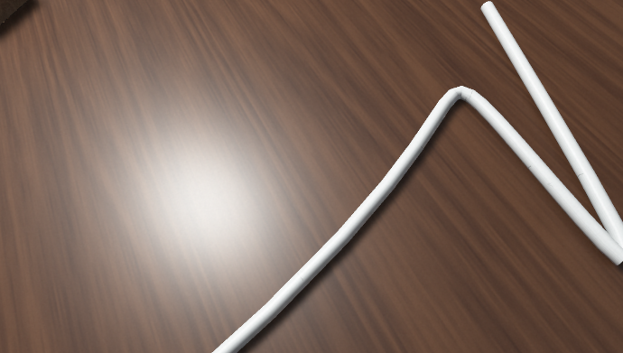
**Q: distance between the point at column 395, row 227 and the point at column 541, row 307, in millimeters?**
About 66 mm, straight-line.

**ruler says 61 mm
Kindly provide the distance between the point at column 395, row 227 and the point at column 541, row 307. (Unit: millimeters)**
Based on your figure, 61 mm.

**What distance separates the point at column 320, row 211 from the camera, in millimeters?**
The depth is 180 mm.

